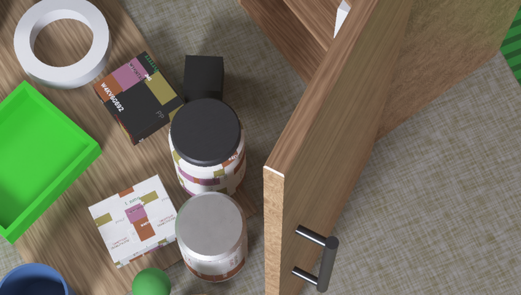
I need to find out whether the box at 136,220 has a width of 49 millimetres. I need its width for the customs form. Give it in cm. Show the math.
Depth ≈ 116.5 cm
Edges: (103, 237), (172, 204)
Size in the image = sqrt((172 - 103)^2 + (237 - 204)^2) = 76 px
Focal length ≈ 1050 px
Physical size = depth * size in the image / focal length = 116.5 * 76 / 1050 = 8.4 cm
